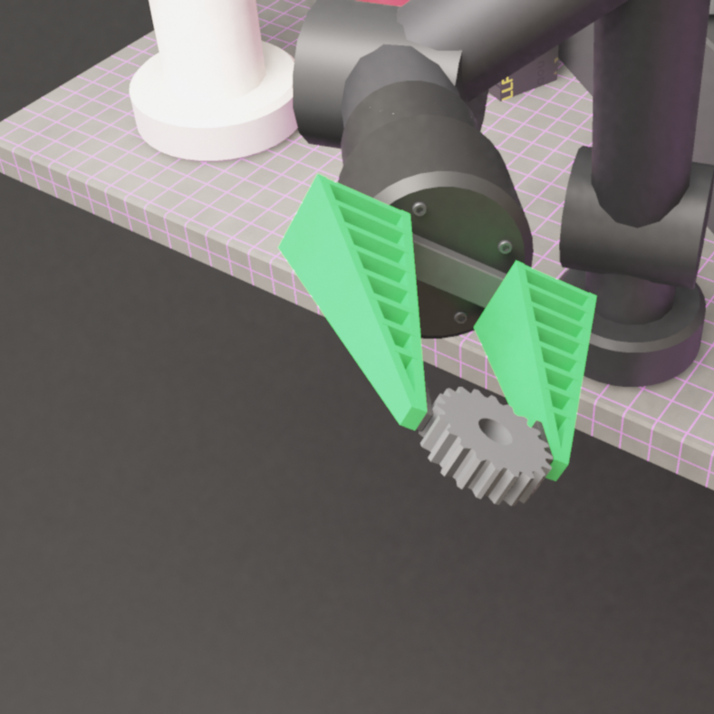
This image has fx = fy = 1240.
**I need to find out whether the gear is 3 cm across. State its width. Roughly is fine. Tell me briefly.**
Maybe 4 cm.

